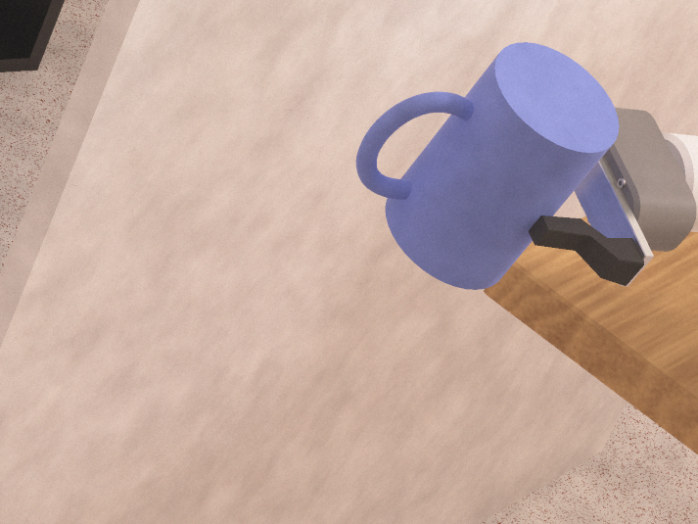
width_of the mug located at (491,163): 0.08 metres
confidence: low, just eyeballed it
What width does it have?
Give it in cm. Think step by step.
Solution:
Distance from the camera ≈ 151.4 cm
Edges: (399, 245), (560, 53)
Size in the image = √((560 - 399)² + (245 - 53)²) = 251 px
Focal length ≈ 3120 px
True size = distance from the camera × size in the image / focal length = 151.4 × 251 / 3120 = 12.2 cm
